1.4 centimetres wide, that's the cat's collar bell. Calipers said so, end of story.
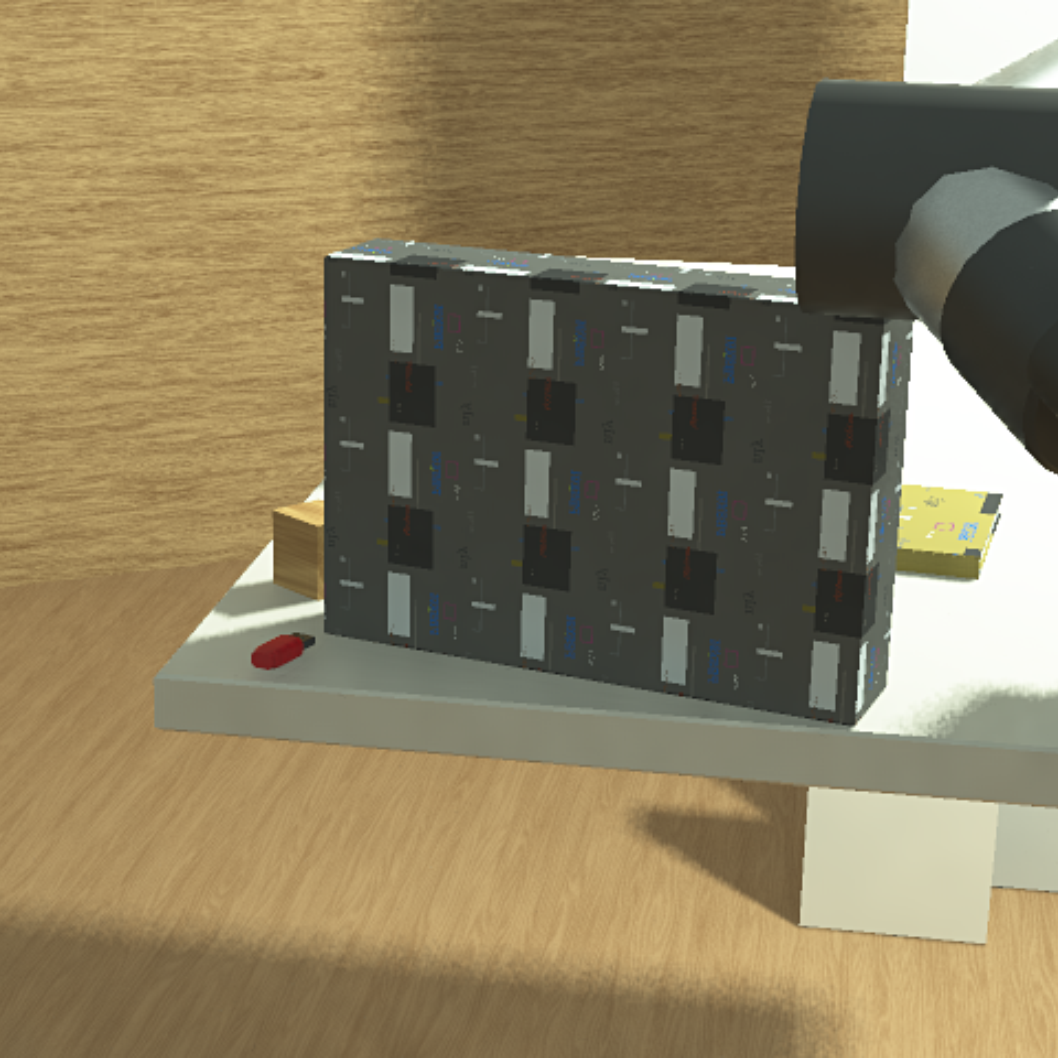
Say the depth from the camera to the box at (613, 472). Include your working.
Actual size ~ 28.4 cm
Edge pixels: (326, 454), (898, 509)
Size in the image = sqrt((898 - 326)**2 + (509 - 454)**2) = 575 px
Focal length ~ 2330 px
Distance = focal length * actual size / size in the image = 2330 * 28.4 / 575 = 115.1 cm
